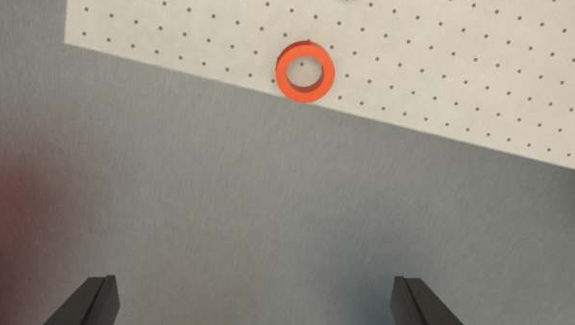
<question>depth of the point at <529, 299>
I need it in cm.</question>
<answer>The depth is 155.9 centimeters.</answer>
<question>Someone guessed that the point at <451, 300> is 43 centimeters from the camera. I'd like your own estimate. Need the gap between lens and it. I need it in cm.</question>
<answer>That's 155.1 centimeters.</answer>
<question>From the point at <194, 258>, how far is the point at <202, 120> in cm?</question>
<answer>Around 46.7 centimeters.</answer>
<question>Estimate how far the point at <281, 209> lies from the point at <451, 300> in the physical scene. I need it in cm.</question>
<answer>Somewhere around 66.2 centimeters.</answer>
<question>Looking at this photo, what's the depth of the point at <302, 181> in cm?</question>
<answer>134 centimeters or so.</answer>
